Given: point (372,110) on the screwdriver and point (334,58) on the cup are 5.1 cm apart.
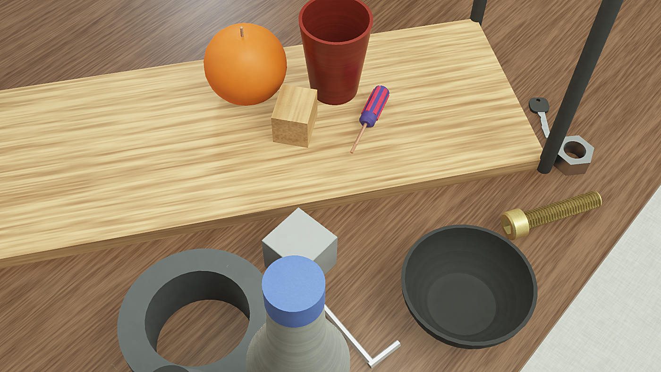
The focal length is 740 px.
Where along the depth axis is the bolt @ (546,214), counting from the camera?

48.8 cm

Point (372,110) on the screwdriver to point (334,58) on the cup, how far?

5.1 cm

